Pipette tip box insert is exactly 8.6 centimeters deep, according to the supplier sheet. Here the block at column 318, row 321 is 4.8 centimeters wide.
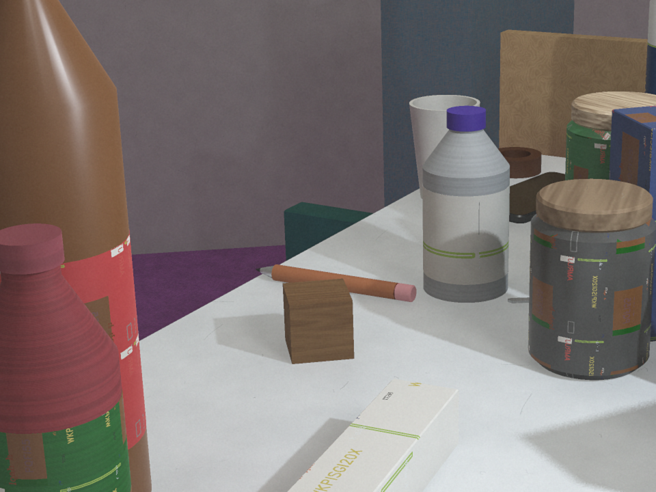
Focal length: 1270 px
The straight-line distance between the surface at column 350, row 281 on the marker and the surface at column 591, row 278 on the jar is 24 centimeters.
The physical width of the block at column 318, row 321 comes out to 4.8 centimeters.
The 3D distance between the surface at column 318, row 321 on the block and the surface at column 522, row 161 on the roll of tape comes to 48.1 centimeters.
